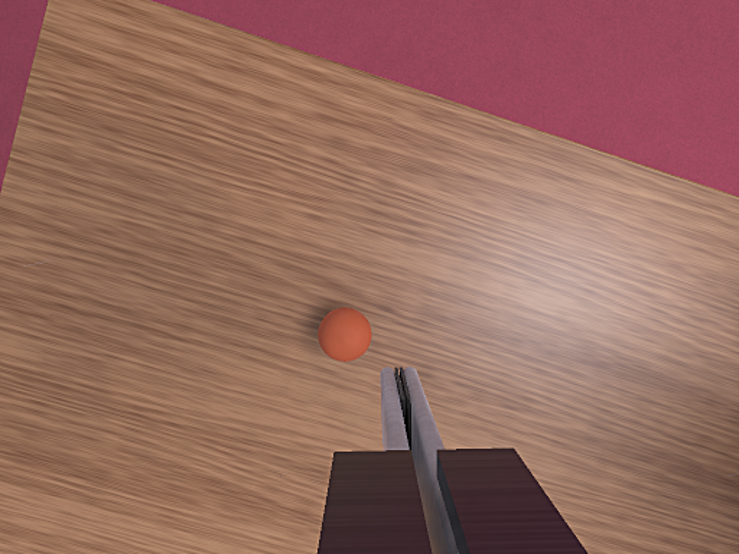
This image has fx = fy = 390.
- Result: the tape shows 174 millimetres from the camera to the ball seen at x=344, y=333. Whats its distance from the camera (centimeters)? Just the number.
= 17.4
